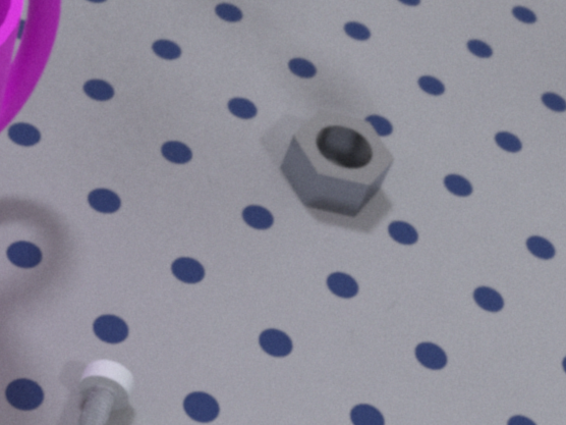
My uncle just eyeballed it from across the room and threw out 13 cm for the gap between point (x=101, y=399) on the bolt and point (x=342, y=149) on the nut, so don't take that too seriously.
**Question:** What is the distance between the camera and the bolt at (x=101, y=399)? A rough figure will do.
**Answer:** The depth is 43 cm.

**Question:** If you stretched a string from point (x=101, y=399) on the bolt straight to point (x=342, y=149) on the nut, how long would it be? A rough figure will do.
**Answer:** 15 cm or so.

